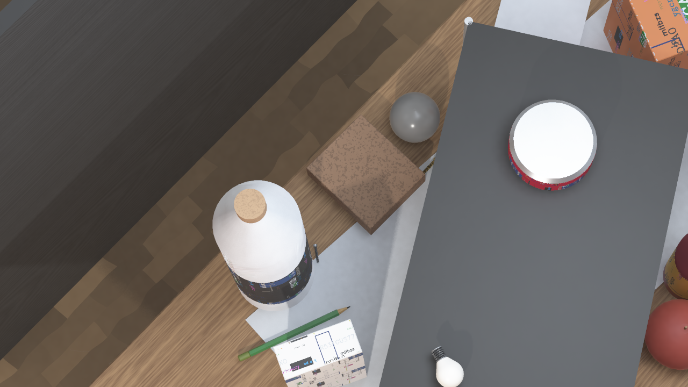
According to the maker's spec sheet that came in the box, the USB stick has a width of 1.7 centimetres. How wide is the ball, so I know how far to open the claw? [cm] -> 6
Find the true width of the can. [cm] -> 8
